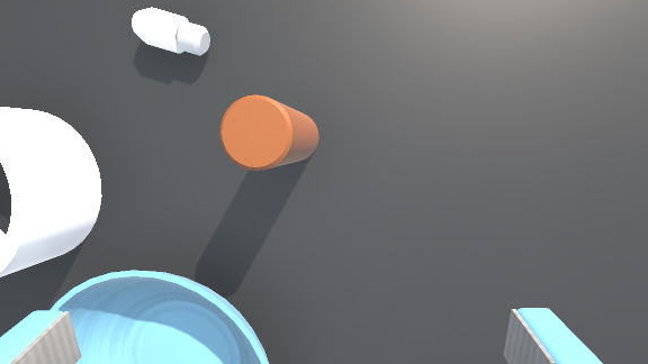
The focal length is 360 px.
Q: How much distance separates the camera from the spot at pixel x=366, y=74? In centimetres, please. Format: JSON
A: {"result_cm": 19.3}
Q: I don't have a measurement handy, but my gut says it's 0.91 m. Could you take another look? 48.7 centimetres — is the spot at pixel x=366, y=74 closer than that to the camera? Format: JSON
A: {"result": true}
